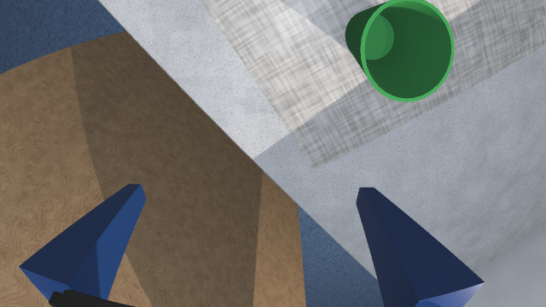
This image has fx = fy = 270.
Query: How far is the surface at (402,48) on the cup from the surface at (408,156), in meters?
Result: 0.143 metres
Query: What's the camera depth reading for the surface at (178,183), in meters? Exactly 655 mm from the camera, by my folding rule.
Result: 0.655 metres
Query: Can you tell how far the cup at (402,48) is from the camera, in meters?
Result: 0.216 metres
